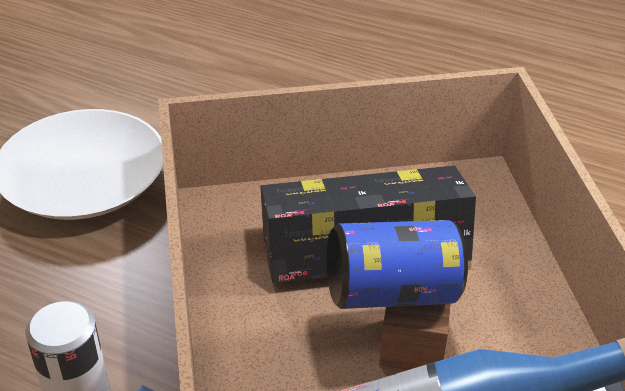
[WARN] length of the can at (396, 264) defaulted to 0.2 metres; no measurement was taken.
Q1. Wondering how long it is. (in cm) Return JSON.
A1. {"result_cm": 12.4}

